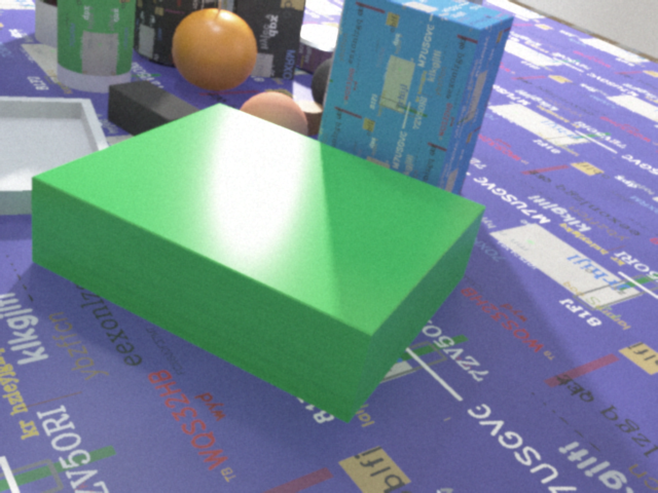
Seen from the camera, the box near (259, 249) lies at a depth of 0.392 m.
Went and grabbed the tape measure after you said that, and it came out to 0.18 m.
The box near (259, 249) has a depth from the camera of 0.18 m.
